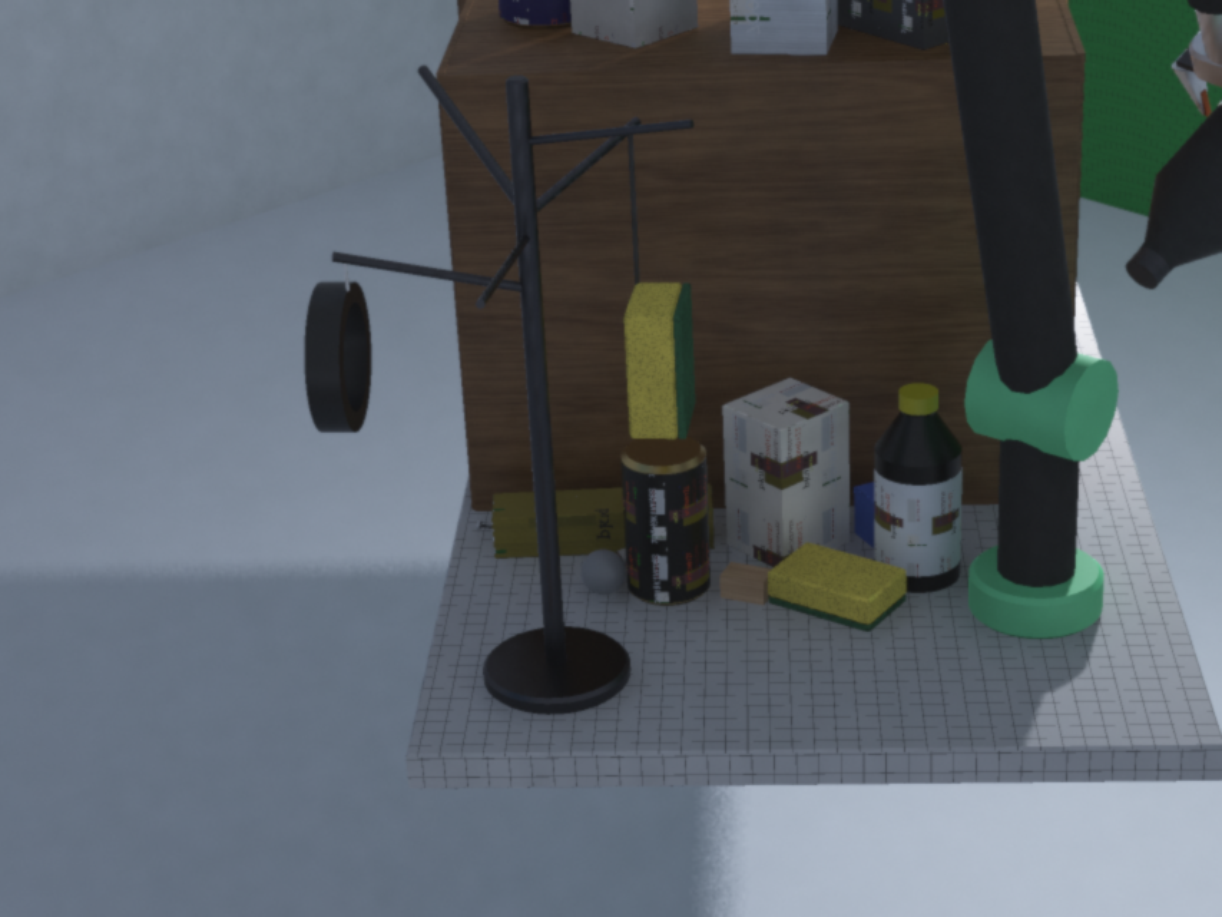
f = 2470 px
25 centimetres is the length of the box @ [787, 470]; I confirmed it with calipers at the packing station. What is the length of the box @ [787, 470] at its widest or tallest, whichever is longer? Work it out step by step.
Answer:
Real size = 25.0 cm, as given
There's nothing to calculate: the length is 25.0 cm.
